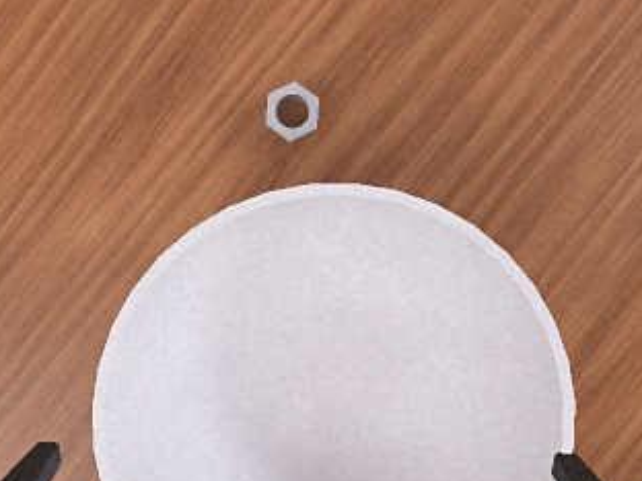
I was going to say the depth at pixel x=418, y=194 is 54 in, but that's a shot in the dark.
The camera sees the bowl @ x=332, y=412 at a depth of 7.9 in.
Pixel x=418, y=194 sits 8 in from the camera.
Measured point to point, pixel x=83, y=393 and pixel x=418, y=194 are 5.2 in apart.
